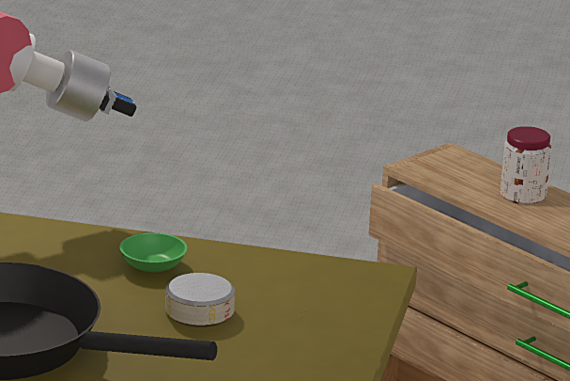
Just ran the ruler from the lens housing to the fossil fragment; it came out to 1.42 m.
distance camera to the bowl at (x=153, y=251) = 2.83 m.
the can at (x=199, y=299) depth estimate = 2.65 m.
